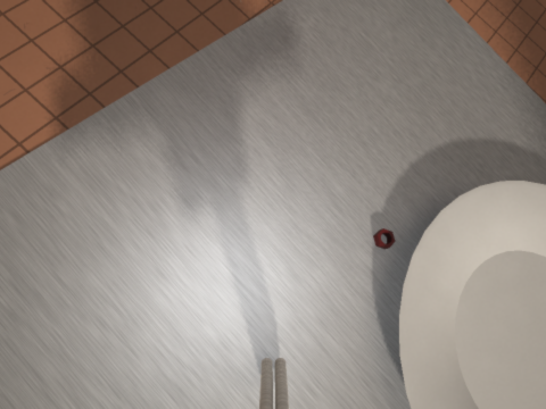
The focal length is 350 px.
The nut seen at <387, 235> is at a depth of 194 mm.
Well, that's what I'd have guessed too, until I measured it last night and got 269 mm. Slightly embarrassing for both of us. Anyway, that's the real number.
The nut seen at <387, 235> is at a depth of 269 mm.
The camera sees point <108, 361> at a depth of 207 mm.
